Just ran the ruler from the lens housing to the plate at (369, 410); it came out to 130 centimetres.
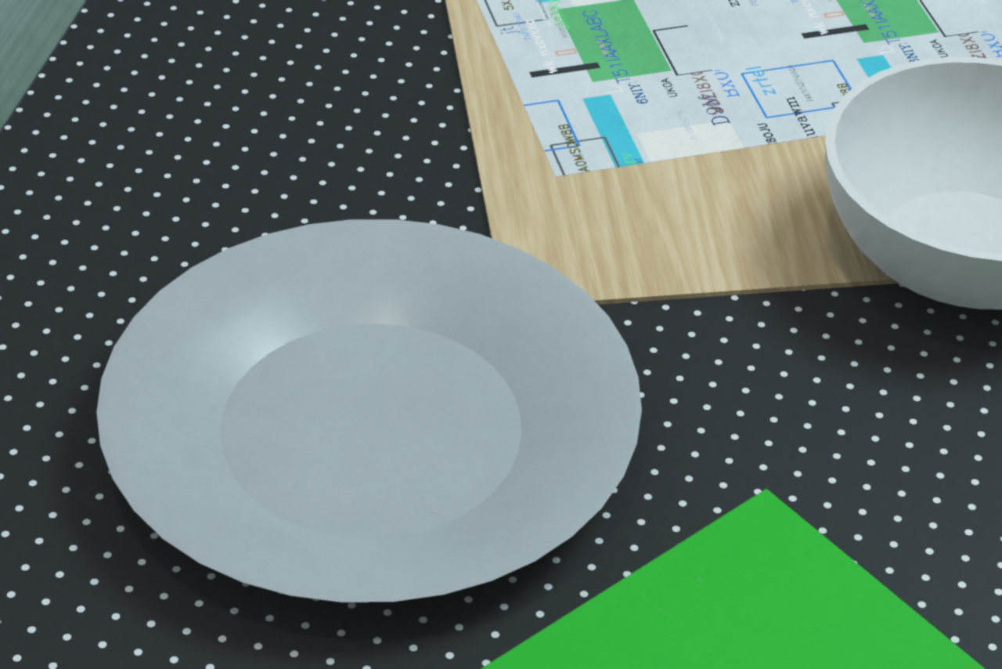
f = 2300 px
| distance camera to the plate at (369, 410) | 130 centimetres |
